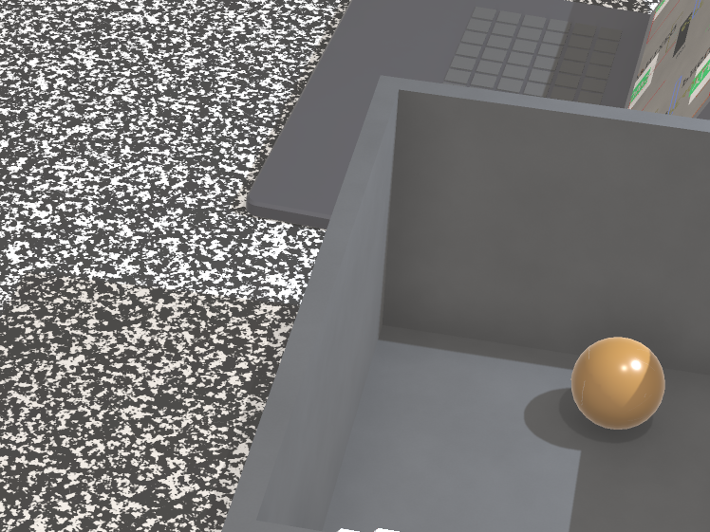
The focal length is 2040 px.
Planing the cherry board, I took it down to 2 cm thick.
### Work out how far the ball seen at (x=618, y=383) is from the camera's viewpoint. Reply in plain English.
Measured from the camera, the ball seen at (x=618, y=383) is 113.6 cm away.

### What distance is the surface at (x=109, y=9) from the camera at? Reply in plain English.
The depth of the surface at (x=109, y=9) is 153.7 cm.

